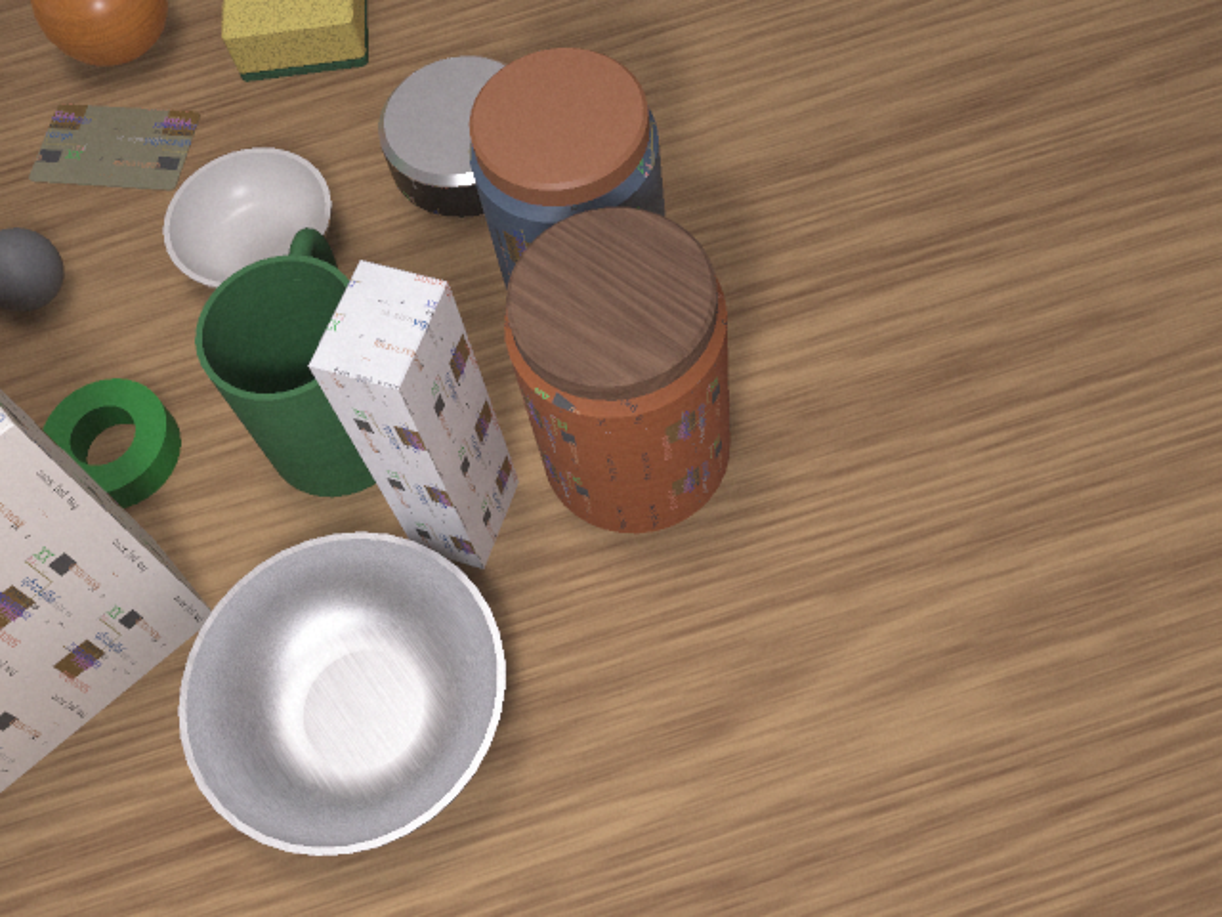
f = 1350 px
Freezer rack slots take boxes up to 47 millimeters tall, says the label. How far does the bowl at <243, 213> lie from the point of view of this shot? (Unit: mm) Somewhere near 716 millimeters.
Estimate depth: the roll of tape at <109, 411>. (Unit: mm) About 659 millimeters.
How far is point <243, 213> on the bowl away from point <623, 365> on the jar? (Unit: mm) ~311 millimeters
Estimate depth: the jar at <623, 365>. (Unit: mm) The depth is 499 millimeters.
